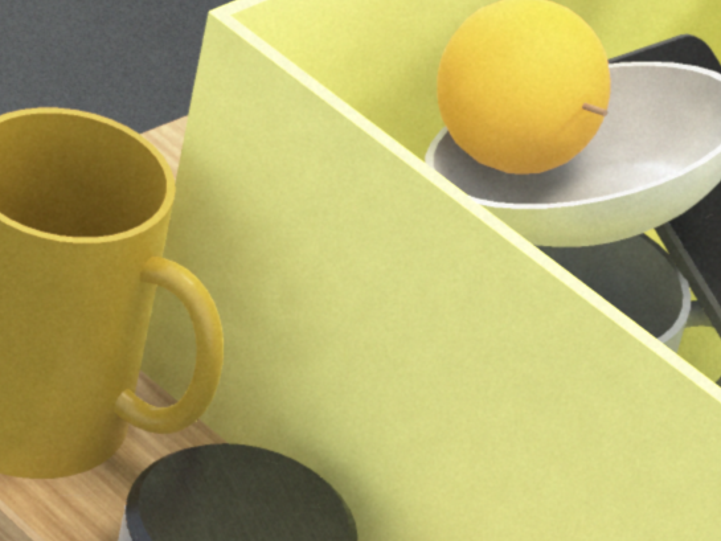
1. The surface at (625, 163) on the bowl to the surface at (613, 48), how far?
Roughly 0.17 metres in a straight line.
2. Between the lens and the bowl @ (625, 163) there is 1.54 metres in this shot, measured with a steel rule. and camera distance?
According to the information above, 1.54 metres.
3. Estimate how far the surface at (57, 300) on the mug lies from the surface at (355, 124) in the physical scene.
I get 0.13 metres.
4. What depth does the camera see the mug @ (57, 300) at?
It's 1.48 metres away.
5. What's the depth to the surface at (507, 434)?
1.45 metres.
